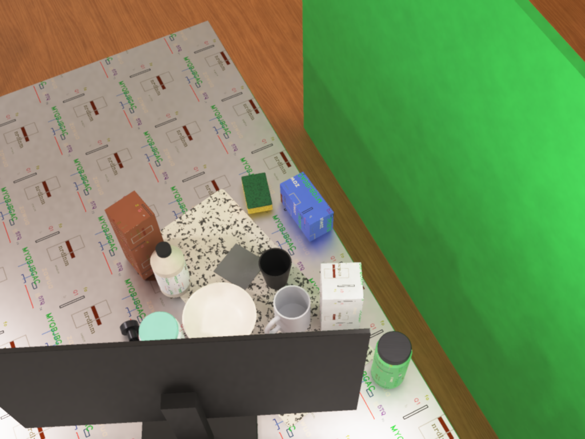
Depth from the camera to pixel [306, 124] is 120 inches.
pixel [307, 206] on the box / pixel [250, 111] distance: 16.3 inches
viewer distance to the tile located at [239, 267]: 76.1 inches
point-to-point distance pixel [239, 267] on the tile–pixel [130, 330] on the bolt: 12.1 inches
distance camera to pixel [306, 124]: 120 inches
